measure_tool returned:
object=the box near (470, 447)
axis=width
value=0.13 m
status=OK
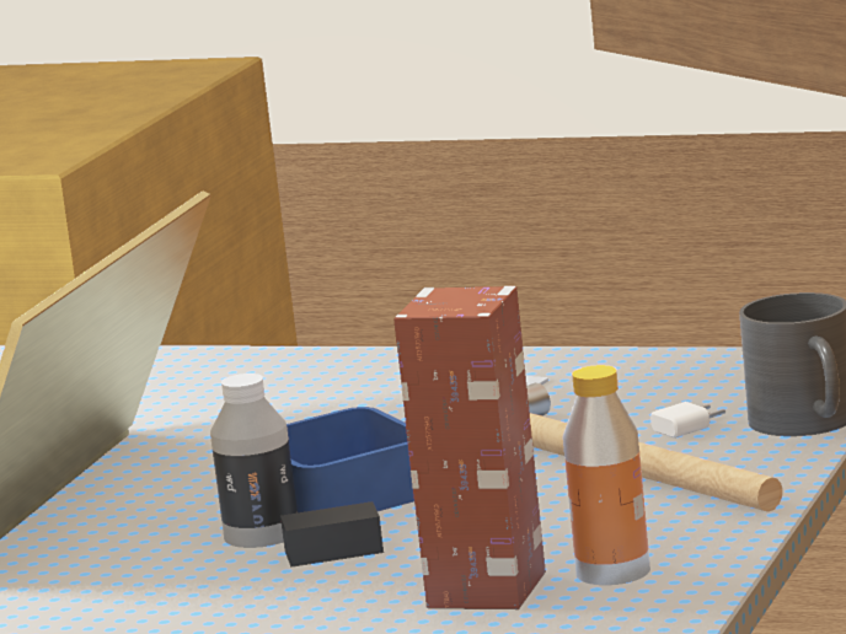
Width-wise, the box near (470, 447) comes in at 0.13 m.
